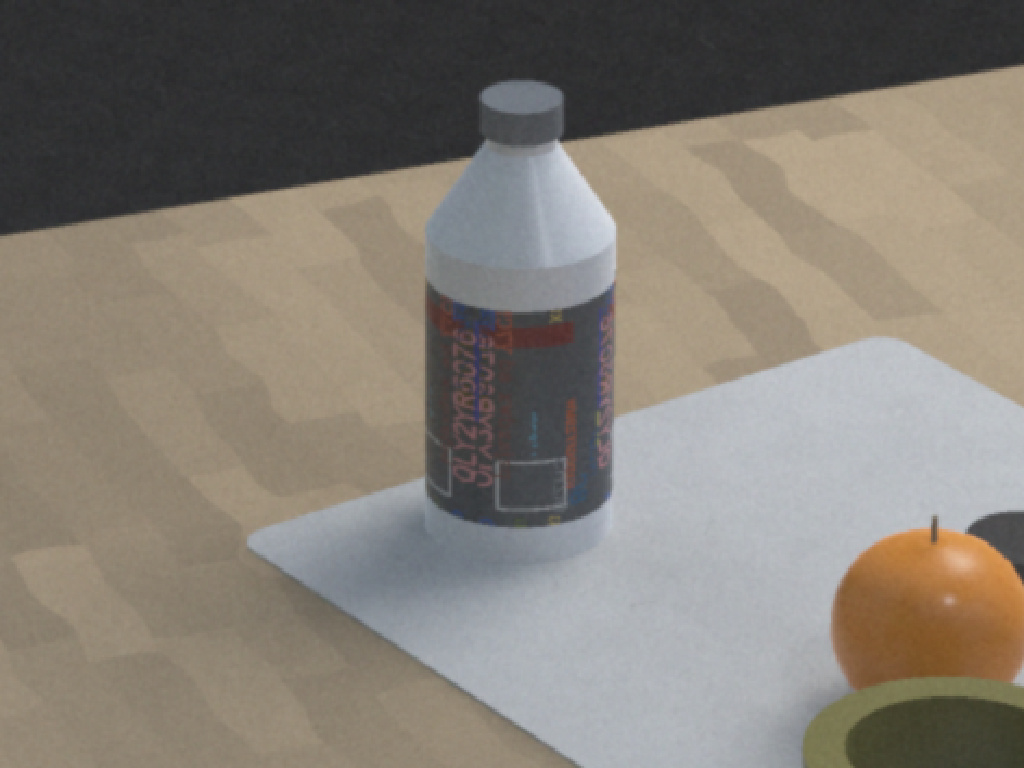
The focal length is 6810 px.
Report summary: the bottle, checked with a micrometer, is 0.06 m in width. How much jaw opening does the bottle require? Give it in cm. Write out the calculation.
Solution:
Actual size ≈ 6.0 cm (as stated)
Answer: 6.0 cm
